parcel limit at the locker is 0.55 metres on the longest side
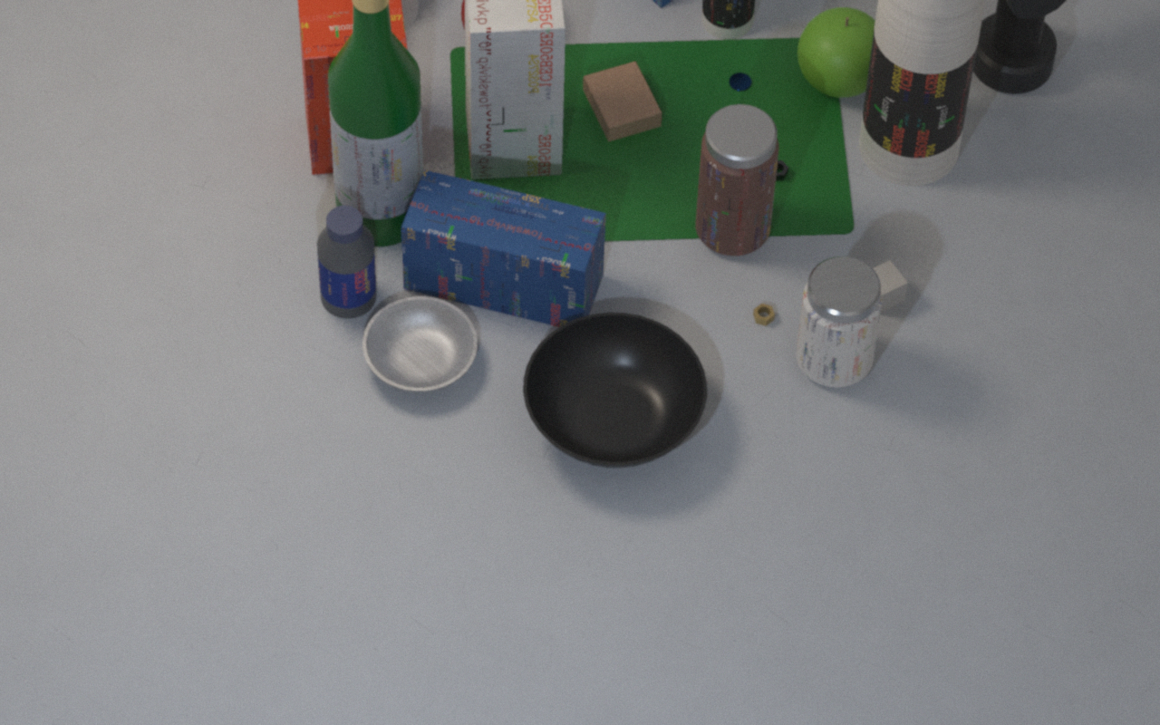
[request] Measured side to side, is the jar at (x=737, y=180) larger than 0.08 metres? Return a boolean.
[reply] false
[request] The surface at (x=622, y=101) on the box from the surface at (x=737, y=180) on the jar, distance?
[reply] They're about 0.2 metres apart.
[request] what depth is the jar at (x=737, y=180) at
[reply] I'd estimate 2.99 metres.
